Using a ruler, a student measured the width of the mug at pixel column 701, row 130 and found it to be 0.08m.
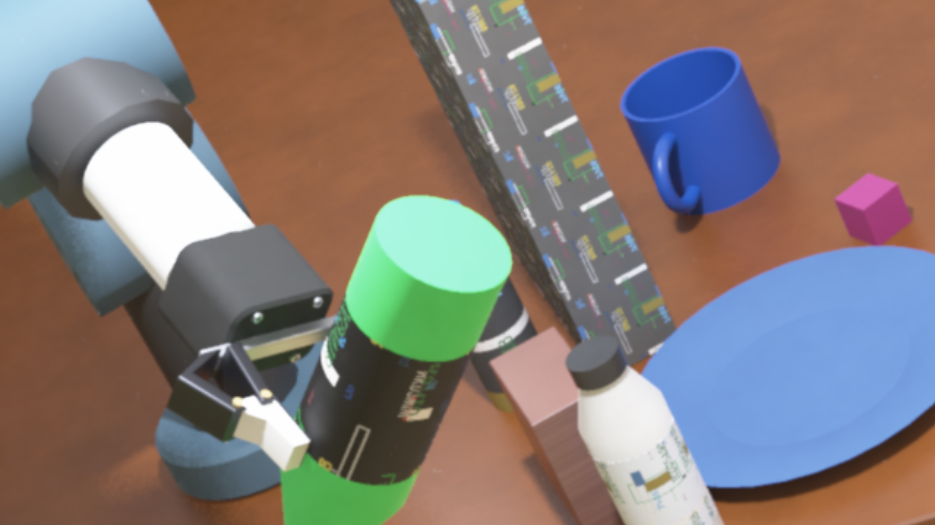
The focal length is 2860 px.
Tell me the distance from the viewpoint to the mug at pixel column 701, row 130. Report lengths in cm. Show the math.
Real size = 8.0 cm (your figure)
Edge pixels: (643, 156), (759, 107)
Size in pixels = √((759 − 643)² + (156 − 107)²) = 126 px
Distance from the camera = focal length × real size ÷ size in pixels = 2860 × 8.0 ÷ 126 = 181.6 cm
